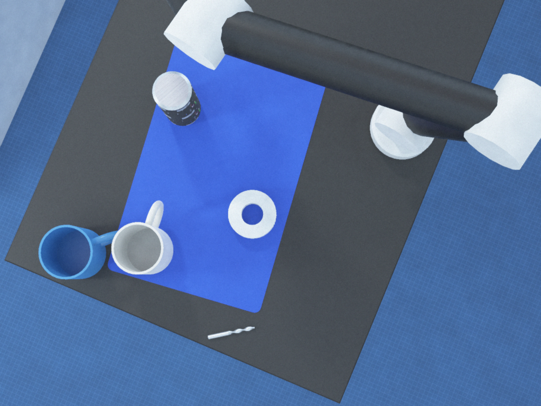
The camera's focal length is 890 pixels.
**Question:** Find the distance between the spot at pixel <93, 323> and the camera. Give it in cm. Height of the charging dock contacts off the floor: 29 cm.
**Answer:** Around 199.9 cm.

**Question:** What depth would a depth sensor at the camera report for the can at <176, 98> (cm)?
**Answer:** The depth is 118.9 cm.

